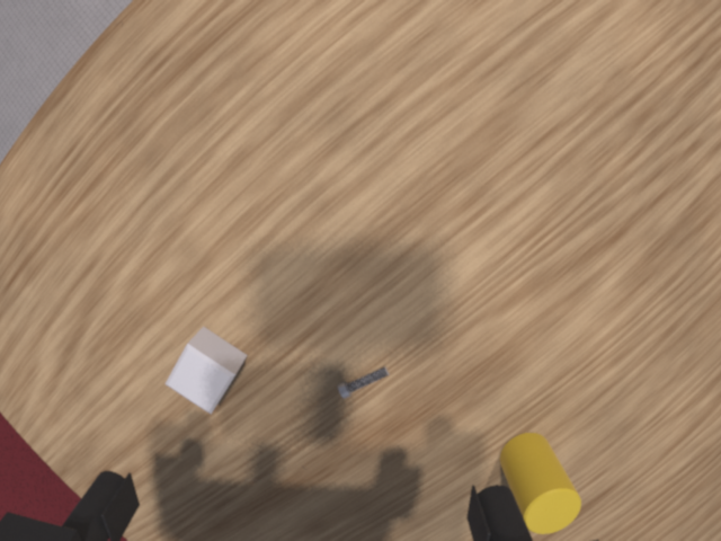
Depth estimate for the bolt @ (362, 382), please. 21.9 centimeters.
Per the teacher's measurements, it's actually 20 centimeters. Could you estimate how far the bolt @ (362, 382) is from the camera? 20 centimeters.
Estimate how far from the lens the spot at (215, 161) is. 18.5 centimeters.
